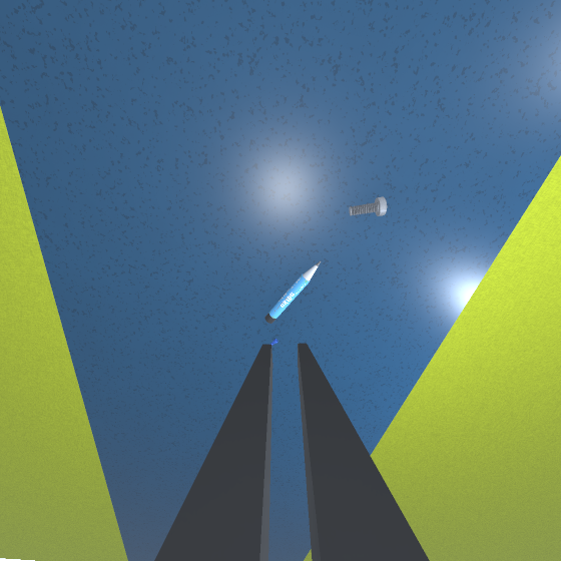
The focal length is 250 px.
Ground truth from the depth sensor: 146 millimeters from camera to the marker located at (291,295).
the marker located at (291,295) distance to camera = 146 millimeters
